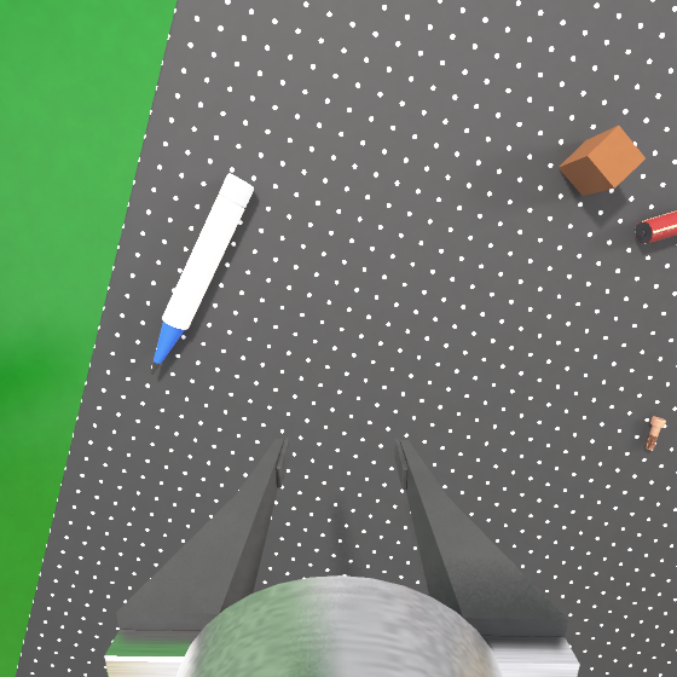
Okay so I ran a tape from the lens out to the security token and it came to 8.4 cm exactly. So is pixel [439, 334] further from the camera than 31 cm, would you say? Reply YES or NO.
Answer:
NO
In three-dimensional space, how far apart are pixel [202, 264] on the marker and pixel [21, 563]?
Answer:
181.1 cm
